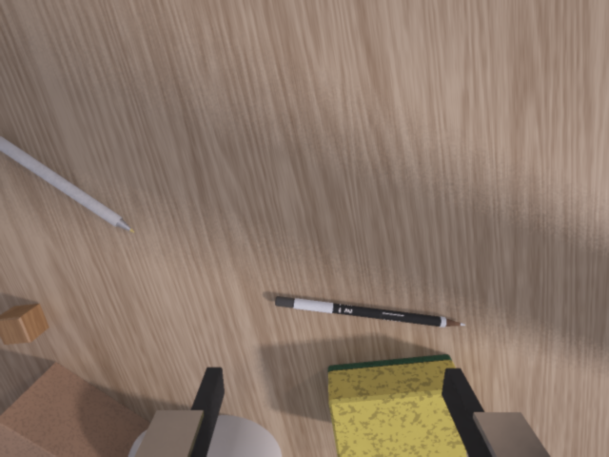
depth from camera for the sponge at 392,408 255 millimetres
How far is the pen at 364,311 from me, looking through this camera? 268 millimetres
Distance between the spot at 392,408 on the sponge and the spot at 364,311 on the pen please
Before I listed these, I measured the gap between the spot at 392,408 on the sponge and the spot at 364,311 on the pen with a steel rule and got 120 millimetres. 120 millimetres
